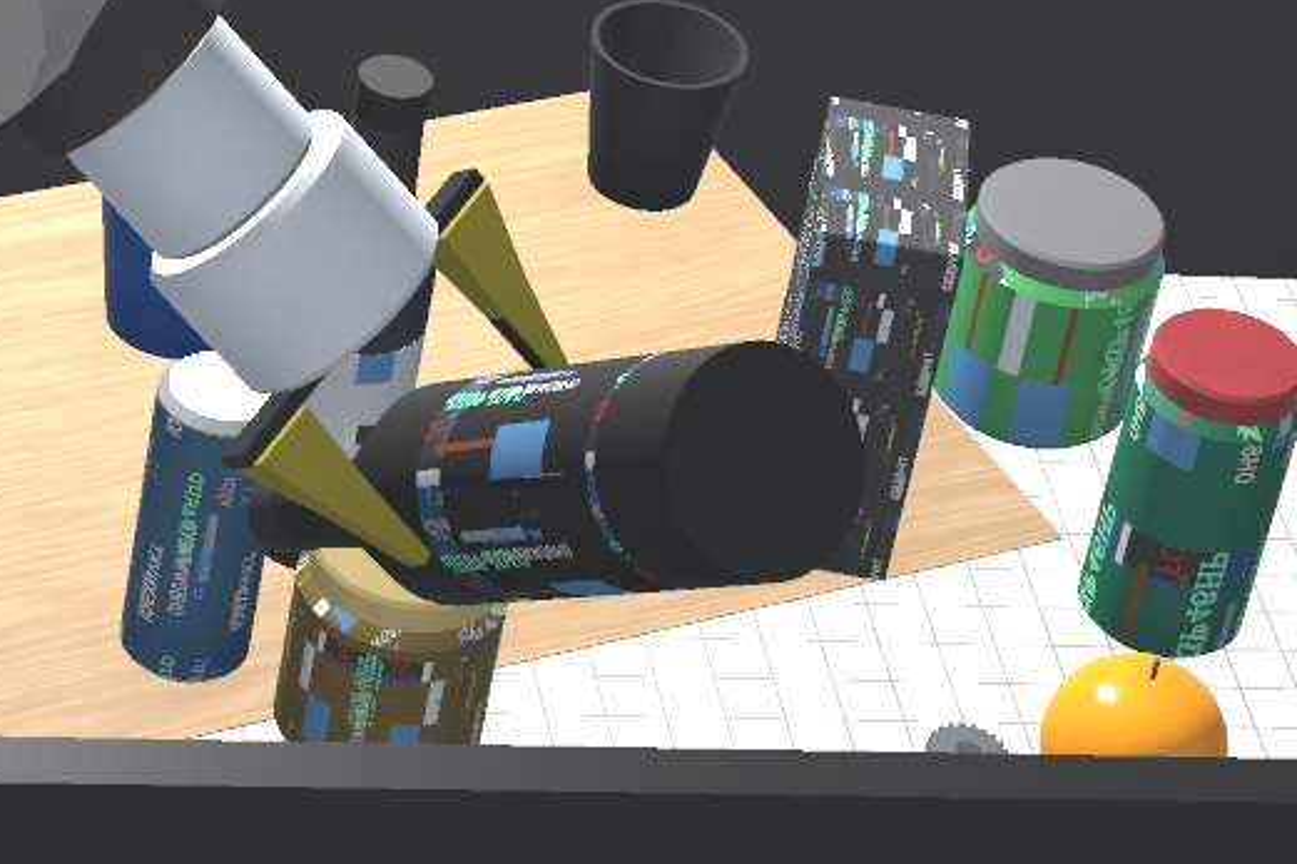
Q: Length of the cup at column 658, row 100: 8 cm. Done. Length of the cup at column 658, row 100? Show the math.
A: Actual size = 8.0 cm (from the question)
So the length is 8.0 cm.
